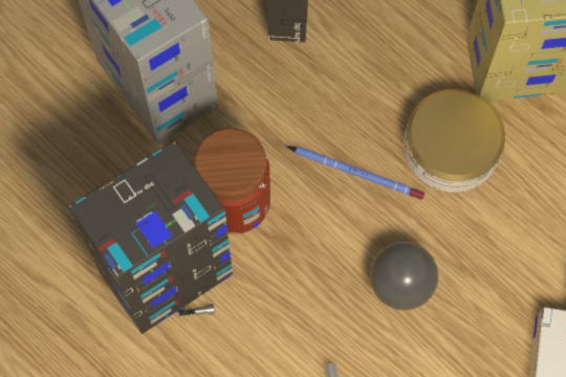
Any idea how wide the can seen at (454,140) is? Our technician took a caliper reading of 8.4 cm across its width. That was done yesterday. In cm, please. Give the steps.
Real span = 8.4 cm (from the question)
There's nothing to calculate: the width is 8.4 cm.
